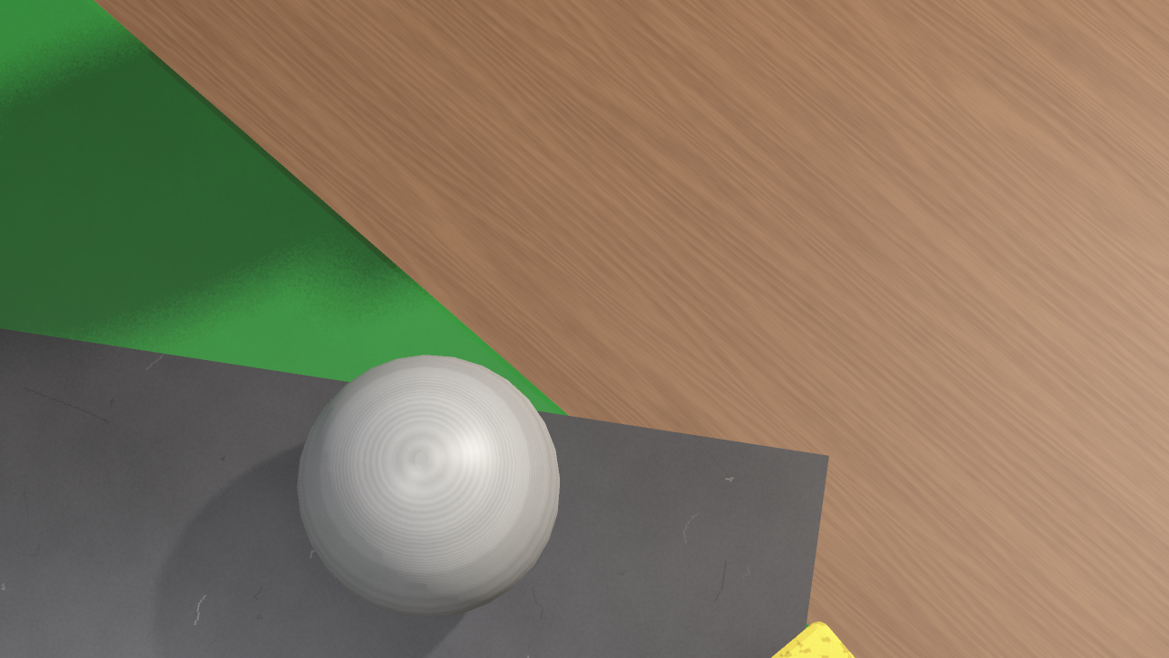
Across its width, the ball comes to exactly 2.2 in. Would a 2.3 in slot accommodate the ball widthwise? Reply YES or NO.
YES

